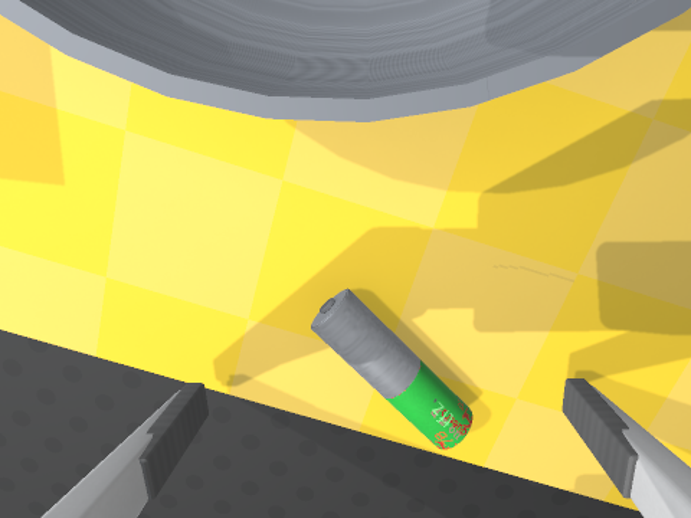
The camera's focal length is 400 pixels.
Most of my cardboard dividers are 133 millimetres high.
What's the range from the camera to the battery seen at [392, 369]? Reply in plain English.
The camera is separated from the battery seen at [392, 369] by 100 millimetres.

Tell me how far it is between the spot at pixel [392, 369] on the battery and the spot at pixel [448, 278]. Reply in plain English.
The 3D distance between the spot at pixel [392, 369] on the battery and the spot at pixel [448, 278] comes to 29 millimetres.

